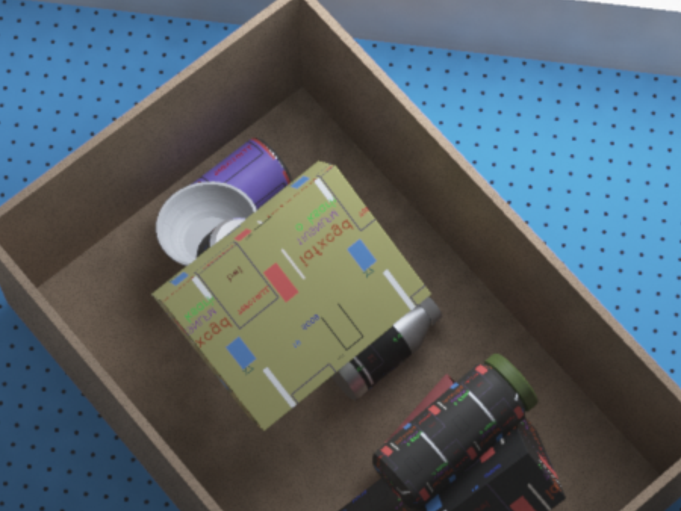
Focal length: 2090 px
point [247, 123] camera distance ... 223 cm.
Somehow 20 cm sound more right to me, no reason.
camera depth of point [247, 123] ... 223 cm.
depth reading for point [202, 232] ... 213 cm.
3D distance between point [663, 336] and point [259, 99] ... 49 cm.
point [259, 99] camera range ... 220 cm.
